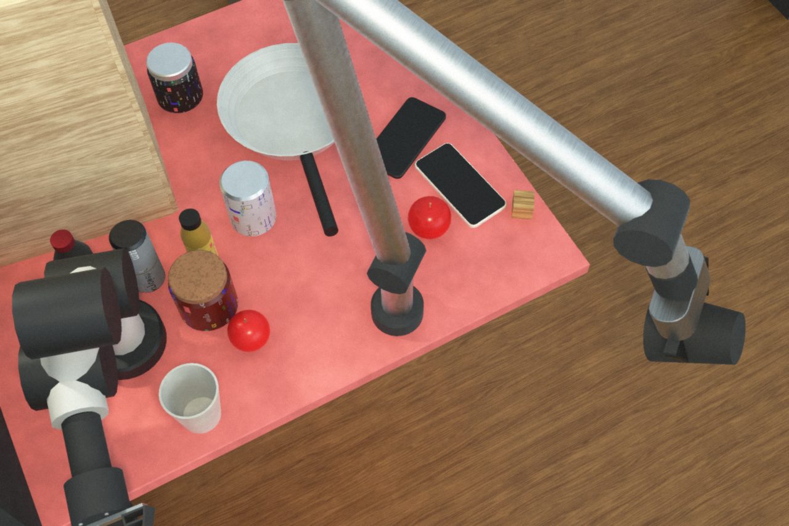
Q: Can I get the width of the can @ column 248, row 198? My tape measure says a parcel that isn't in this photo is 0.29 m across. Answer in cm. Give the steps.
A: Distance from the camera ~ 142.6 cm
Edge pixels: (225, 205), (271, 192)
Apparent span = sqrt((271 - 225)**2 + (205 - 192)**2) = 48 px
Focal length ~ 950 px
True span = distance from the camera * apparent span / focal length = 142.6 * 48 / 950 = 7.2 cm
